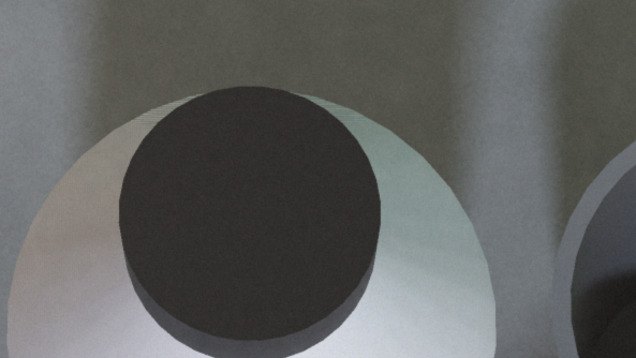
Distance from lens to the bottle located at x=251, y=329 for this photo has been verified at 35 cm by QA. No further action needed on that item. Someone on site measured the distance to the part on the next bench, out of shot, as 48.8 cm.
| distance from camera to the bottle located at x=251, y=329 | 35 cm. |
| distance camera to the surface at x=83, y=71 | 57.3 cm. |
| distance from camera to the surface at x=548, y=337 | 56.2 cm. |
